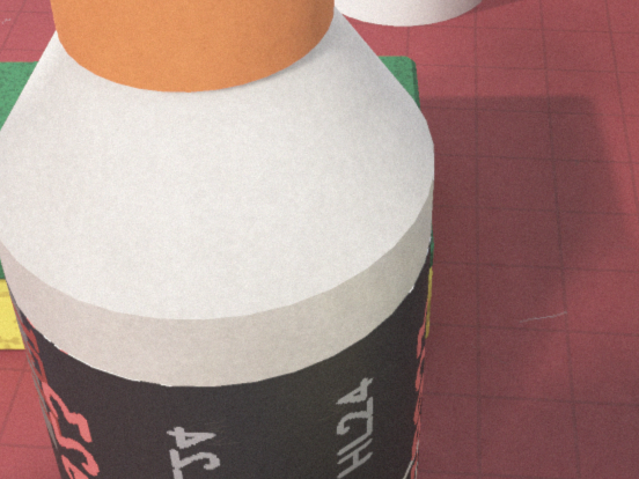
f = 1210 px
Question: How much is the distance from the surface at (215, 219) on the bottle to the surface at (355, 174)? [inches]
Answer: 0.6

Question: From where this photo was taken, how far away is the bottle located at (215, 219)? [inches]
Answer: 4.8

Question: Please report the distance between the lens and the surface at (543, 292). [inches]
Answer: 9.1

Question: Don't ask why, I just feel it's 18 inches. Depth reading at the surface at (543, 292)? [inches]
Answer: 9.1

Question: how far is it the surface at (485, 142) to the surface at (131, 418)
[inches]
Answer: 5.6

